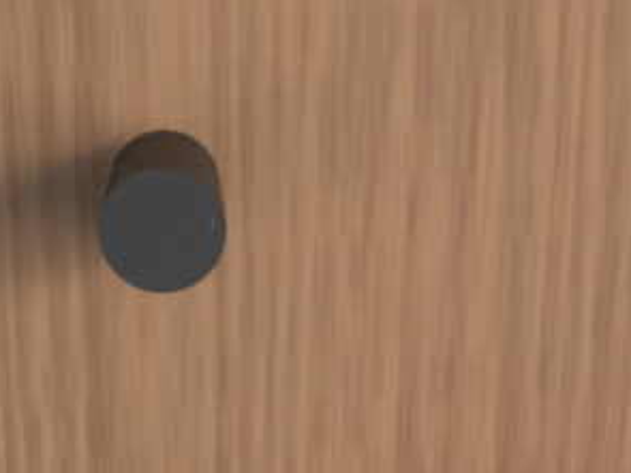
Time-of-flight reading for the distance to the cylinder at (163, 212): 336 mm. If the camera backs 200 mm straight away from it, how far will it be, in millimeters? 536 mm
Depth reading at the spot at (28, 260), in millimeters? 393 mm
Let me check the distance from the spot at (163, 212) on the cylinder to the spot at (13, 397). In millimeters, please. 105 mm
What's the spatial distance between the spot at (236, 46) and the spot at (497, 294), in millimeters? 112 mm
